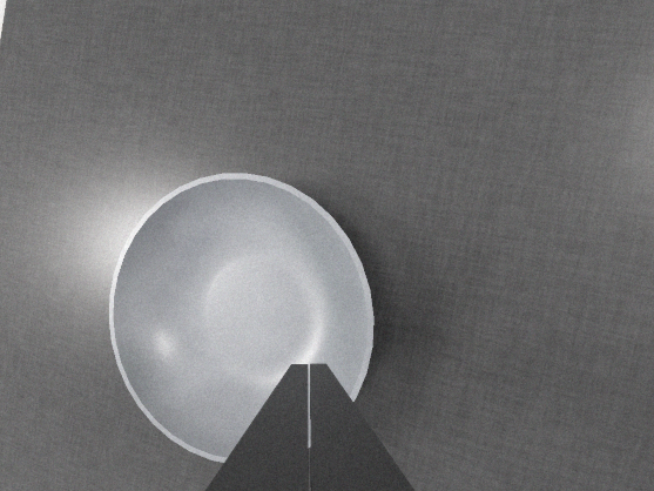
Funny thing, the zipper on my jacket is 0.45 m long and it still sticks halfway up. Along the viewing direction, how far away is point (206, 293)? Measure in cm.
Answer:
25.4
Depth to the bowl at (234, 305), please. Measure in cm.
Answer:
24.9
